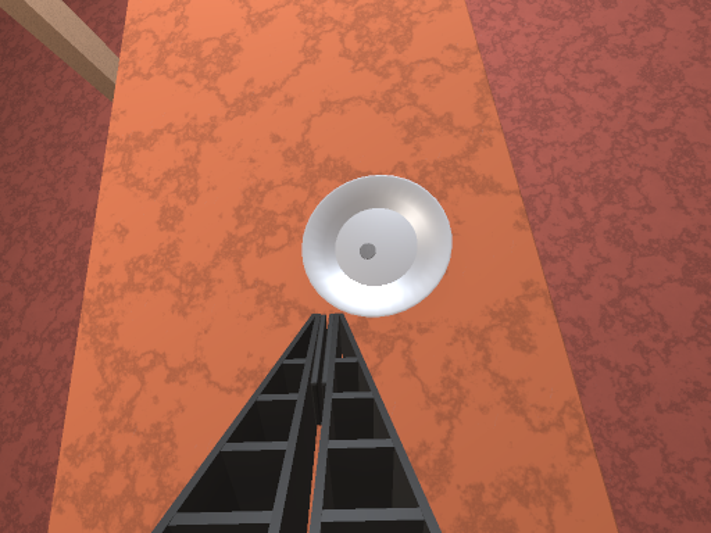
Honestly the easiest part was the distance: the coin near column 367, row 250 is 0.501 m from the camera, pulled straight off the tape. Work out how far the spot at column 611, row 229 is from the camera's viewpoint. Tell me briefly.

In camera coordinates, the spot at column 611, row 229 has a depth of 1.246 m.

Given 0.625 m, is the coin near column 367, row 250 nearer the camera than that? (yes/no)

yes

